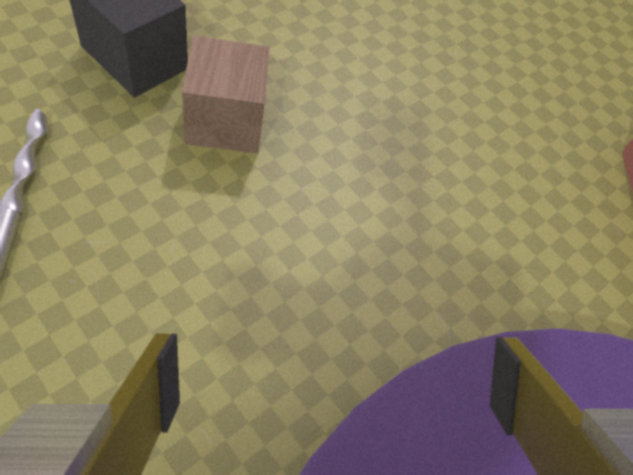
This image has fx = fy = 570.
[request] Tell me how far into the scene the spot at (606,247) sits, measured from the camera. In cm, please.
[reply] 28.4
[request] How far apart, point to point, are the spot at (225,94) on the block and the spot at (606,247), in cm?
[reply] 20.1
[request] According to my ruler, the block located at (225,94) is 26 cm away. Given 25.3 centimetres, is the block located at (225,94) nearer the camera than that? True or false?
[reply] false
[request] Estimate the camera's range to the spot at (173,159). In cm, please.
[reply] 28.3
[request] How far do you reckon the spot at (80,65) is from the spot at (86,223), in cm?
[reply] 9.8
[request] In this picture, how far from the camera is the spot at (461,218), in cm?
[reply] 29.4
